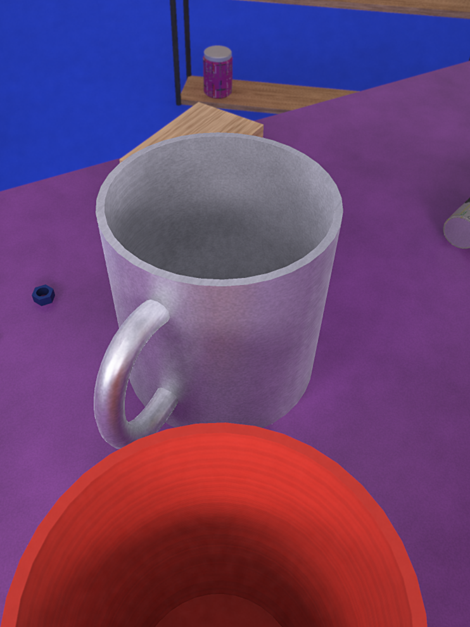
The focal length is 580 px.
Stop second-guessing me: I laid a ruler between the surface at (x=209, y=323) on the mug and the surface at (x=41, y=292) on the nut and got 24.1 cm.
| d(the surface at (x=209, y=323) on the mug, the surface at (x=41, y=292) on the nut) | 24.1 cm. |
